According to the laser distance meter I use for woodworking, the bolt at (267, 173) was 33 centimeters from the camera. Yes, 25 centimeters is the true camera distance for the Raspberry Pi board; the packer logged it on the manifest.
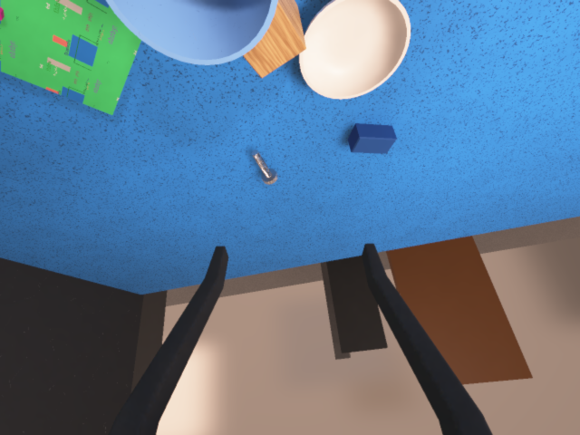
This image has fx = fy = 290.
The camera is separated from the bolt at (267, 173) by 33 centimeters.
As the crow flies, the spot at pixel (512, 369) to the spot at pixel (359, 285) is 97 centimeters.
